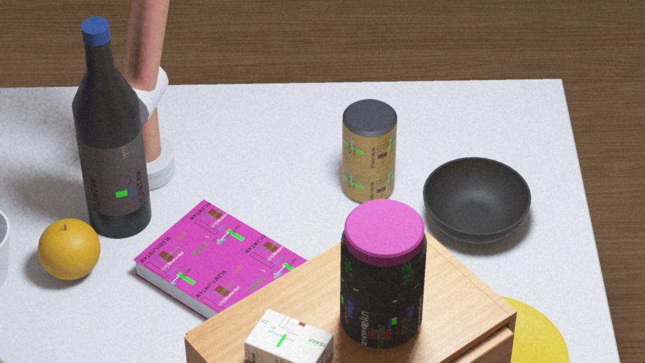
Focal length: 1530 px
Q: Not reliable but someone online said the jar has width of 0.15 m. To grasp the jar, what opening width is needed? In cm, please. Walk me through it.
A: Depth: about 133.5 cm
Edge pixels: (340, 273), (424, 274)
Apparent size = sqrt((424 - 340)^2 + (274 - 273)^2) = 84 px
True size = depth * apparent size / focal length = 133.5 * 84 / 1530 = 7.3 cm
